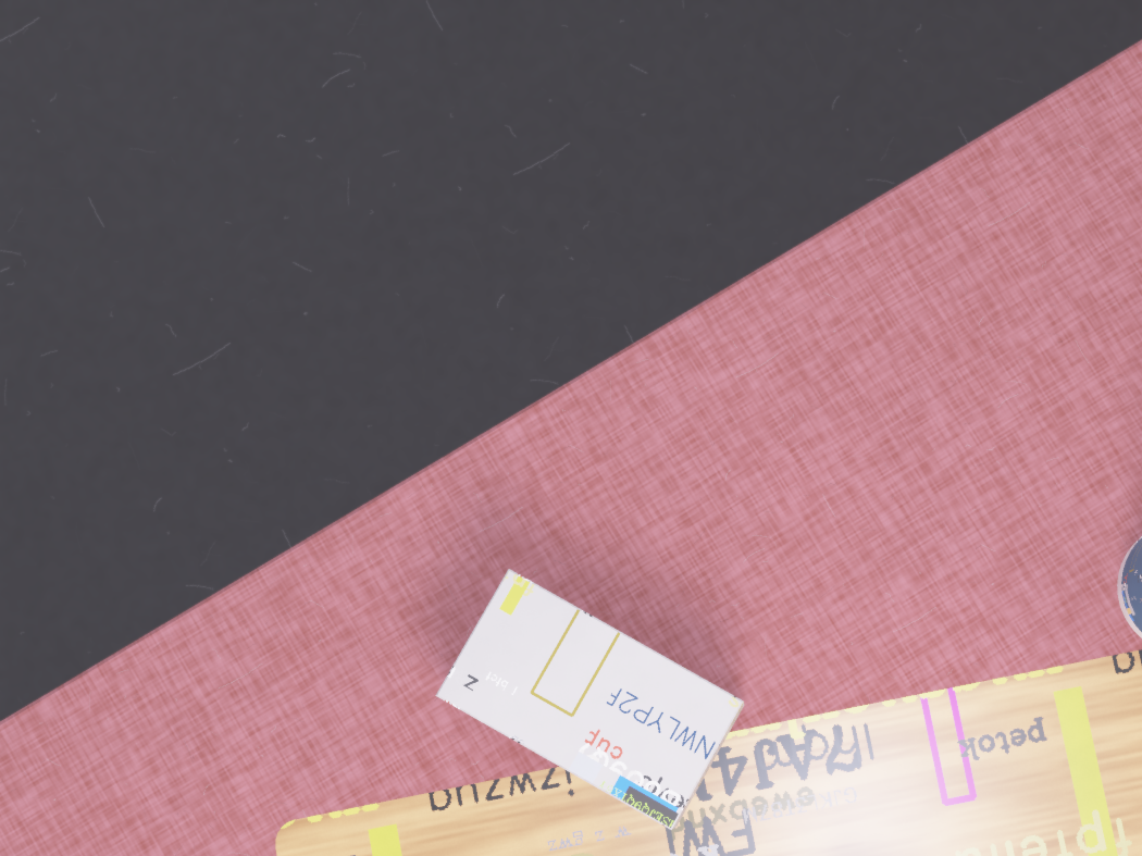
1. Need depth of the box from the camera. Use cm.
Roughly 112.6 cm.
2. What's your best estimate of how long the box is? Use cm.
Roughly 12.9 cm.
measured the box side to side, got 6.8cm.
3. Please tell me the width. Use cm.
6.8 cm.
